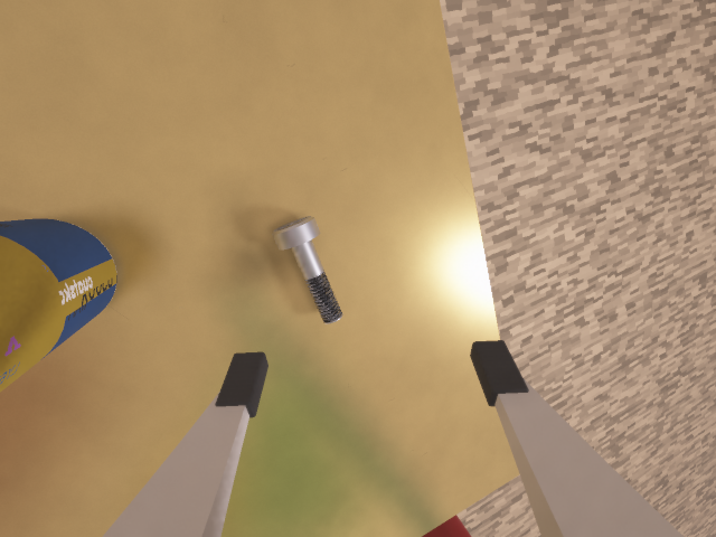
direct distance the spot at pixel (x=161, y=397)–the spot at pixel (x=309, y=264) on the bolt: 13.9 cm
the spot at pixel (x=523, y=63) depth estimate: 124 cm
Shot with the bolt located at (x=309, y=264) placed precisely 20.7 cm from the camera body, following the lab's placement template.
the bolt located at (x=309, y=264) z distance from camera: 20.7 cm
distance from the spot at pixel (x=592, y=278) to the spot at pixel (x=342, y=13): 160.1 cm
